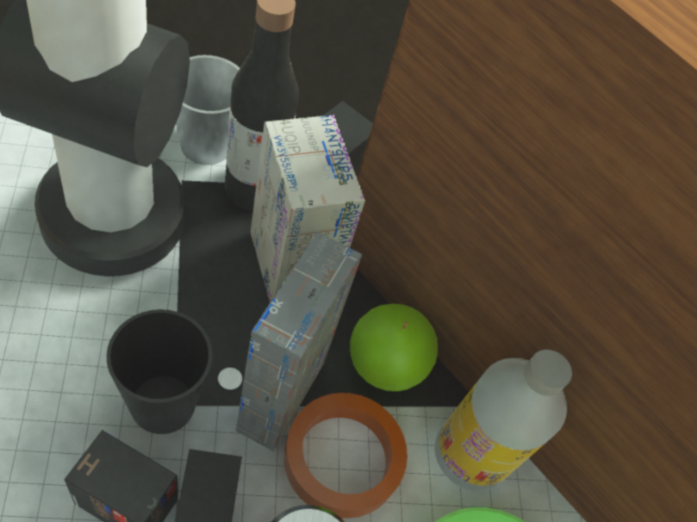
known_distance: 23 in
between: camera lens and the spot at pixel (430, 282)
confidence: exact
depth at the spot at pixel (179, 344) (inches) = 21
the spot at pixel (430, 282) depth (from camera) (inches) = 23
